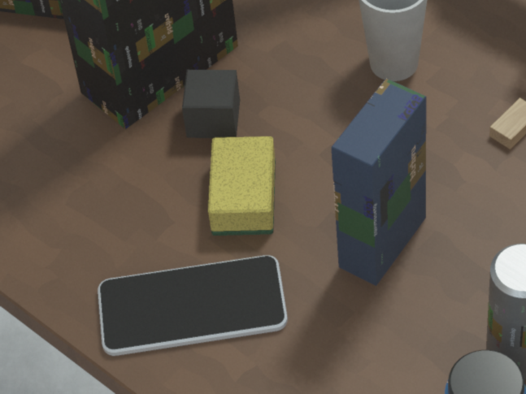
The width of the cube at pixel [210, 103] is 5cm.
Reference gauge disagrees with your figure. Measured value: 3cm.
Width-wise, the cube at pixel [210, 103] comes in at 3cm.
